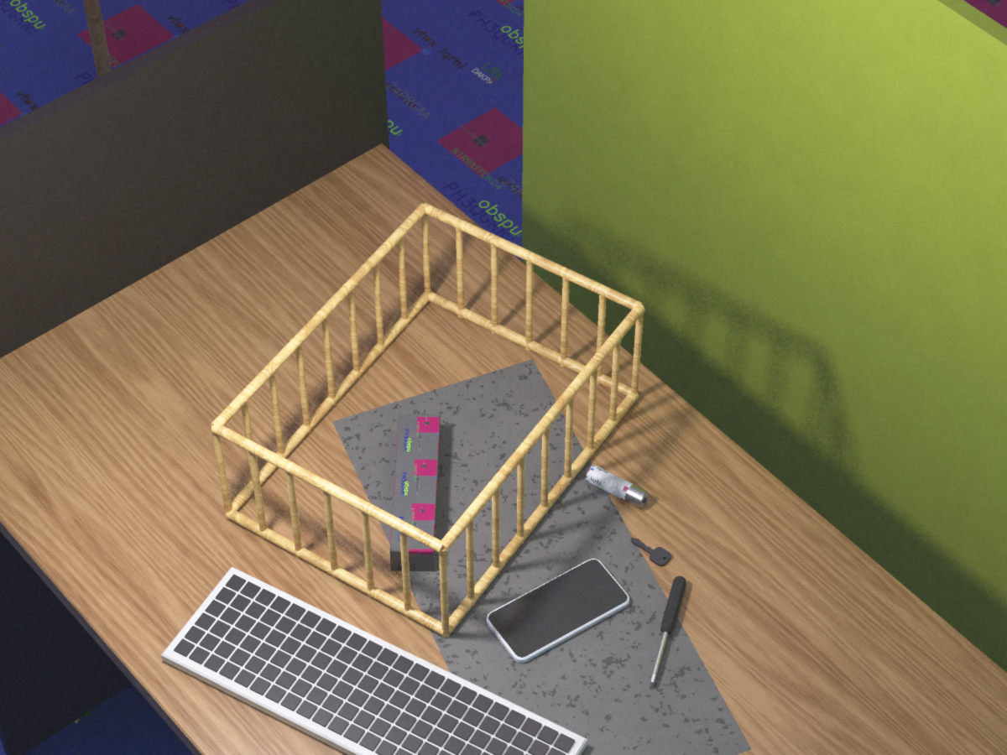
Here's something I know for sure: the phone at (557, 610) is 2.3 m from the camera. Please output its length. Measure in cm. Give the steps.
Depth ≈ 230.0 cm (as stated)
Edge pixels: (500, 641), (613, 579)
Apparent size = √((613 - 500)² + (641 - 579)²) = 129 px
Focal length ≈ 2170 px
Real size = depth · apparent size / focal length = 230.0 · 129 / 2170 = 13.7 cm
